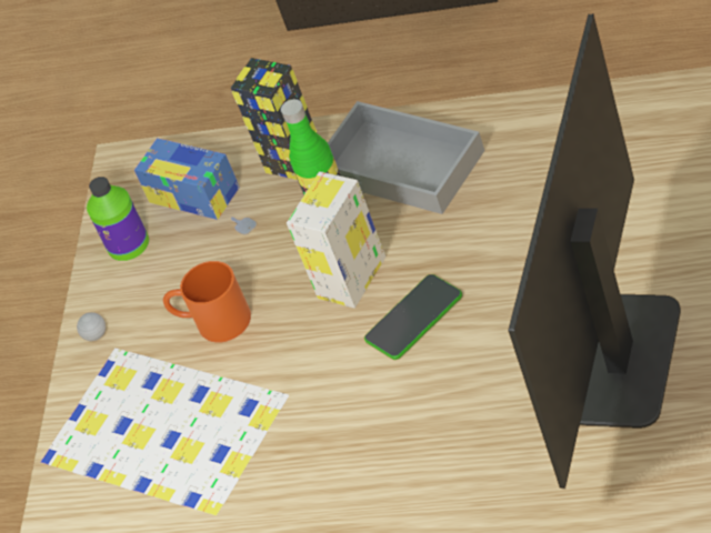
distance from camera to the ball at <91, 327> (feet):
11.2
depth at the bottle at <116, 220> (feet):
11.3
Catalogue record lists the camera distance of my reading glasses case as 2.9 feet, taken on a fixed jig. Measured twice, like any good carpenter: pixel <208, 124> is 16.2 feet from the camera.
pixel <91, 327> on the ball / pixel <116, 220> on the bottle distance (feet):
0.5
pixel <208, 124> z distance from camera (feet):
16.2
